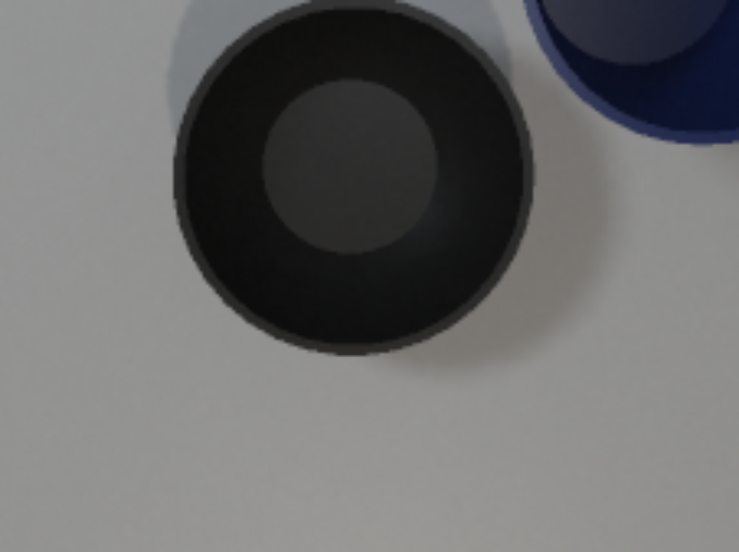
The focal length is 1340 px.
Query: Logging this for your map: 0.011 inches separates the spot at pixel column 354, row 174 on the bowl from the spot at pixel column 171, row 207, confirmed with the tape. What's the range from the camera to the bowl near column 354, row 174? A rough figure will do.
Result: 16 inches from the camera.
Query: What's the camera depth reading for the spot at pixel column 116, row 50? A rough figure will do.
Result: About 15 inches.
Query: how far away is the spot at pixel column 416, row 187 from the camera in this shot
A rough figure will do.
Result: Depth: 16 inches.
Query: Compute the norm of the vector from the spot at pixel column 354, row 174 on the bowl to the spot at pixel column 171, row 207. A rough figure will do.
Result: I think there's been a mix-up: it looks like 2 inches, not 0.011 inches.
